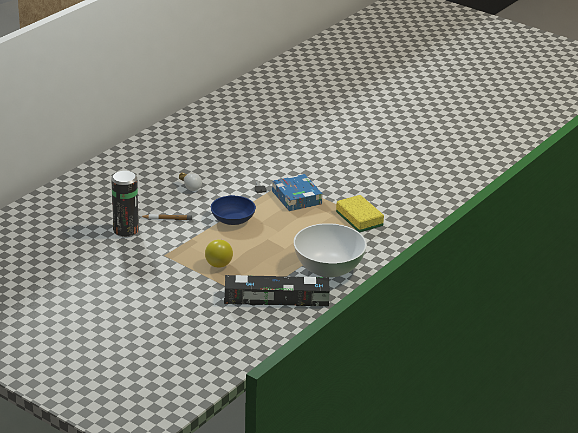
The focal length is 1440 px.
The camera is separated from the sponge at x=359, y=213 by 305 cm.
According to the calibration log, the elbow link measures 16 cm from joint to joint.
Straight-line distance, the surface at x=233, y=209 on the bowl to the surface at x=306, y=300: 37 cm.
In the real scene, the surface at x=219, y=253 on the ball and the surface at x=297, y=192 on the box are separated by 31 cm, point to point.
